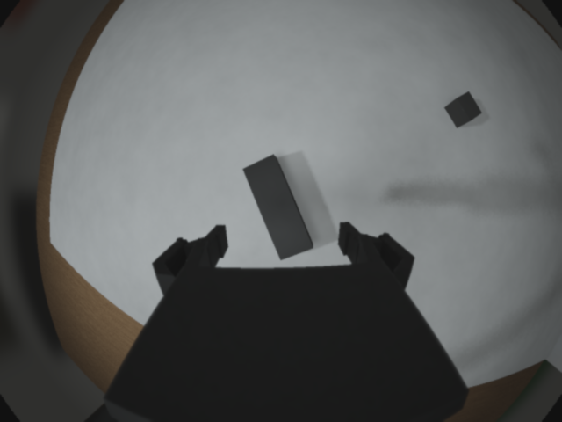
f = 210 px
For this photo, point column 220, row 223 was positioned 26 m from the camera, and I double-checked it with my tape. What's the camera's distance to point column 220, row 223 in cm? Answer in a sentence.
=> That 26 m doesn't fit this picture. I'd estimate 25.7 cm.
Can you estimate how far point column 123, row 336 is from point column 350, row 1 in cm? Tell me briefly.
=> ~275.9 cm
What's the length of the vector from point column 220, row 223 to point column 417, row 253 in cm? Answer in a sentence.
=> It's about 25.3 cm.
